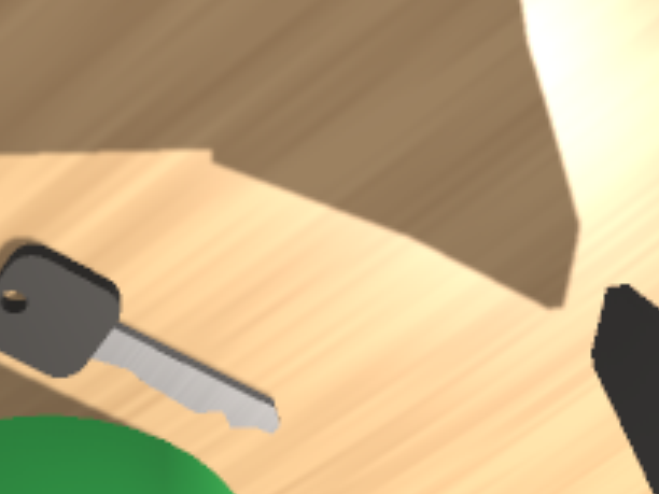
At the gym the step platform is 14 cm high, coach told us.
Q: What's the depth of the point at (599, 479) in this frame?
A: Approximately 18.2 cm.
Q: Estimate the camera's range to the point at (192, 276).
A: Roughly 14.4 cm.
